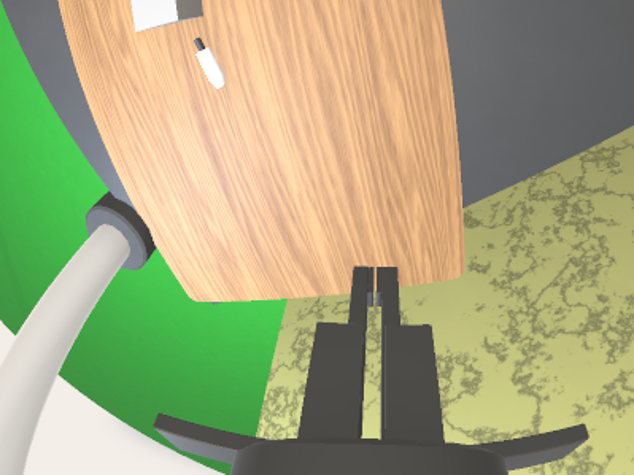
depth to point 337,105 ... 24.2 centimeters
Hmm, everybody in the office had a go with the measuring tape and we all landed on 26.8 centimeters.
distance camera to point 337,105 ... 26.8 centimeters
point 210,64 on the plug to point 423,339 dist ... 25.2 centimeters
